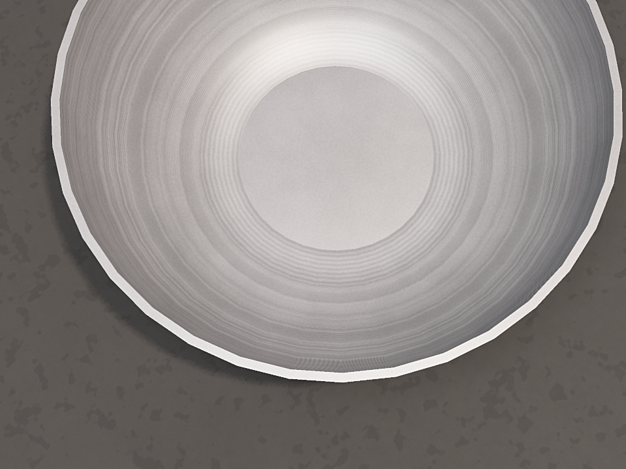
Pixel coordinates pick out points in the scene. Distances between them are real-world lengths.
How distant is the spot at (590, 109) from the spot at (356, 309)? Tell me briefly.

Close to 4.5 inches.

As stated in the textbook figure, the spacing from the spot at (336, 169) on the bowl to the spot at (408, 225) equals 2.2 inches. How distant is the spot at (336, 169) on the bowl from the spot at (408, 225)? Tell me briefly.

2.2 inches, as you mentioned.

